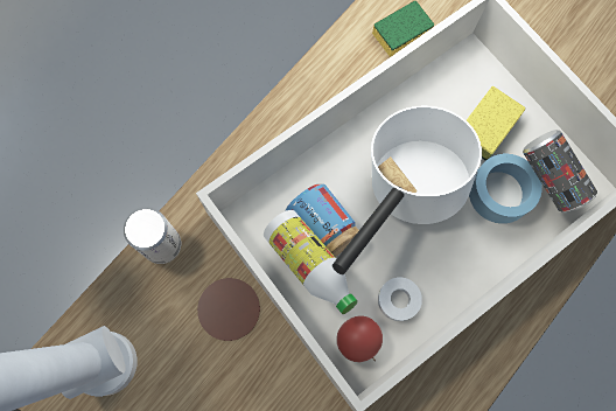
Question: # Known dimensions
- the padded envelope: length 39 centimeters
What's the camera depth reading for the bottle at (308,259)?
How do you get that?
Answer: Physical size ≈ 17.9 cm
Edge pixels: (274, 217), (350, 309)
Apparent size = √((350 - 274)² + (309 - 217)²) = 119 px
Focal length ≈ 630 px
Depth = focal length · physical size / apparent size = 630 · 17.9 / 119 = 94.8 cm
